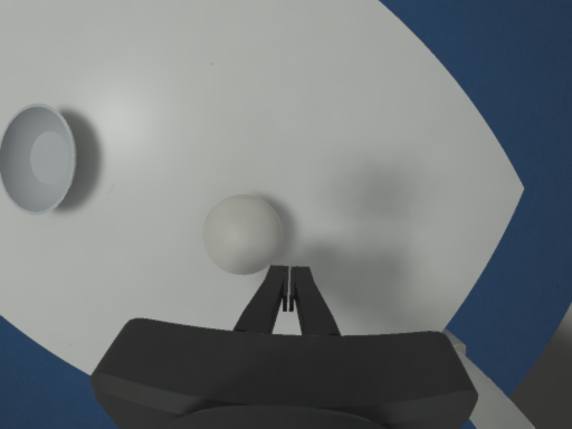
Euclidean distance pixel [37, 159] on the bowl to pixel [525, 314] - 3086mm.
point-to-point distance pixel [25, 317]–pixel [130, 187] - 242mm.
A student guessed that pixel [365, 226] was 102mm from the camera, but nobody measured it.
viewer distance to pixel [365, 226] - 290mm.
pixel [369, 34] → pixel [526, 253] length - 2205mm.
